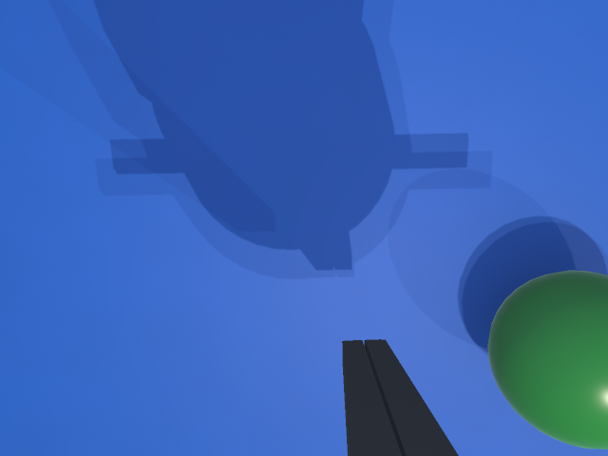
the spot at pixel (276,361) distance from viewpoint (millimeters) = 183
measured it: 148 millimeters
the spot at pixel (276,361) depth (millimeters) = 148
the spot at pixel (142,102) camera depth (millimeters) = 127
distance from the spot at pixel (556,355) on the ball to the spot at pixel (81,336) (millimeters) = 137
